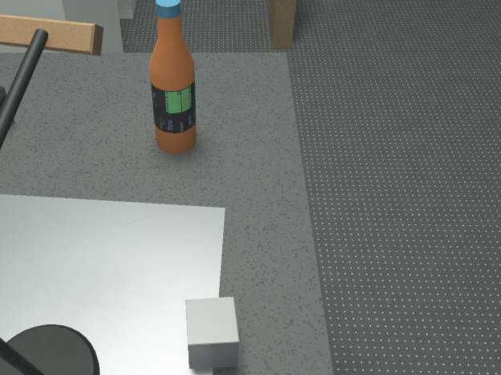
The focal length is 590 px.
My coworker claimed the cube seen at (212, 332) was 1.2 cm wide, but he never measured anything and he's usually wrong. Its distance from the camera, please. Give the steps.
Real size ~ 4.9 cm
Edge pixels: (186, 334), (236, 331)
Apparent size = sqrt((236 - 186)**2 + (334 - 331)**2) = 50 px
Distance = focal length * real size / apparent size = 590 * 4.9 / 50 = 57.8 cm
